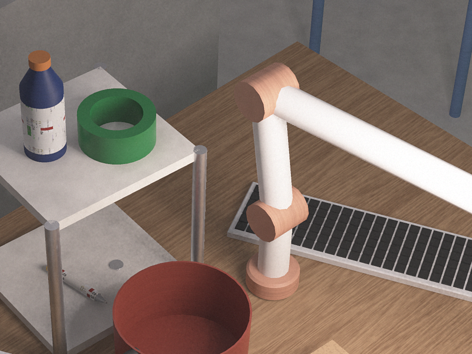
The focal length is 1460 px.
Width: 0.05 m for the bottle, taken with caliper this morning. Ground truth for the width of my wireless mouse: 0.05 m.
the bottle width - 0.05 m
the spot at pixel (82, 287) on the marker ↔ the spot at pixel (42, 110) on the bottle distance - 0.29 m
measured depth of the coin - 1.91 m
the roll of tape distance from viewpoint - 1.7 m
